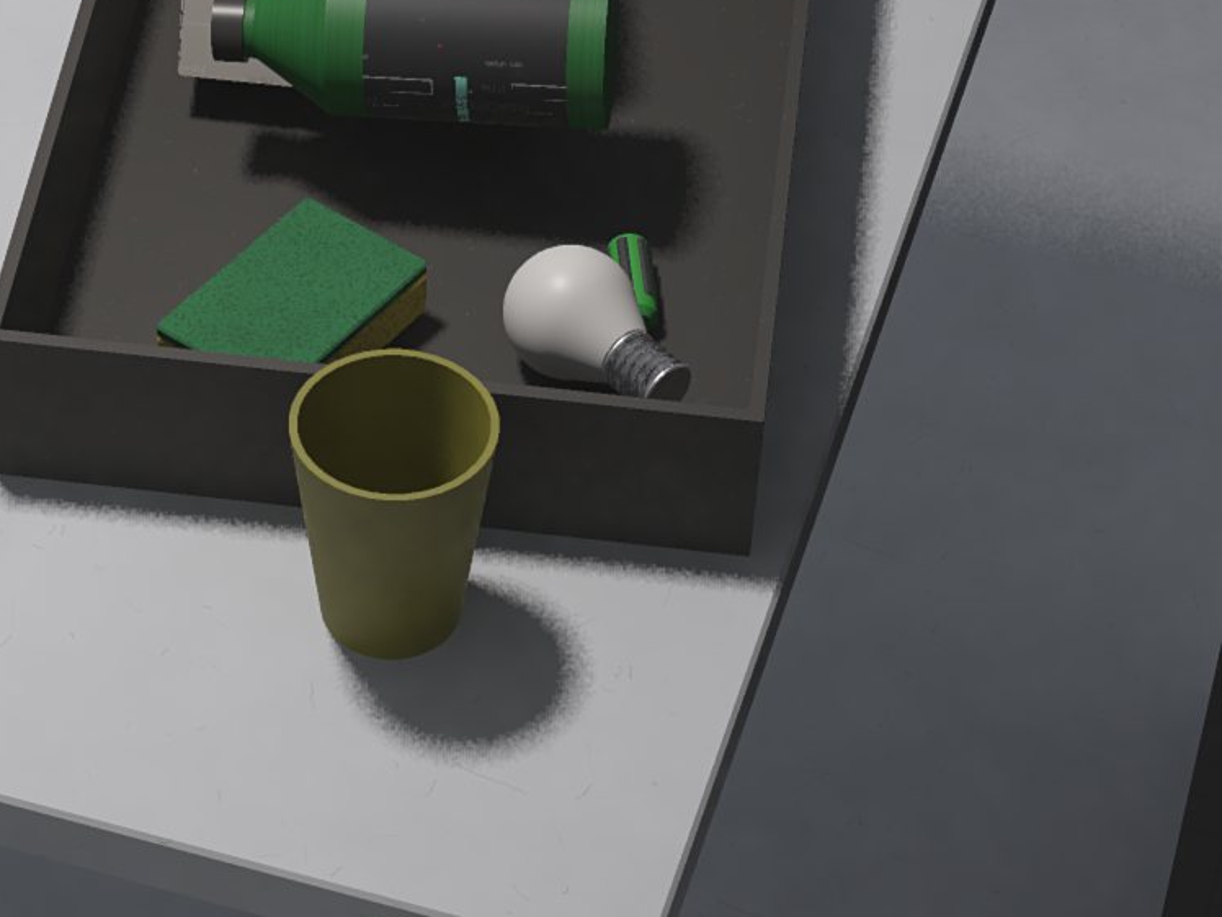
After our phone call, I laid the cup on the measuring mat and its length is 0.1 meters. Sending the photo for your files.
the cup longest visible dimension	0.1 meters
